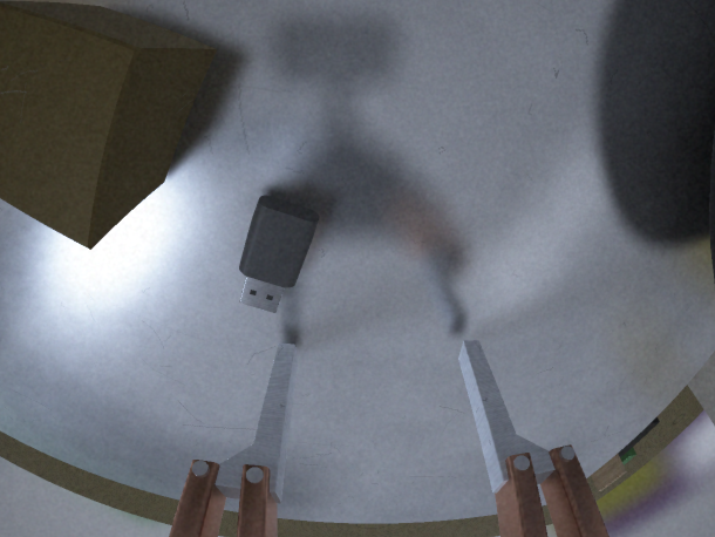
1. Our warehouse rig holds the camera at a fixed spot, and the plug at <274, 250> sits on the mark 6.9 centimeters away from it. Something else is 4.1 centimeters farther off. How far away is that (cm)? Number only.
11
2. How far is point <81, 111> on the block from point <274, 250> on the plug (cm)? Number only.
4.4
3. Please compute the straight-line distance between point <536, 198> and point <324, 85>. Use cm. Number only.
5.1
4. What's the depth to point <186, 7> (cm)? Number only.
4.7
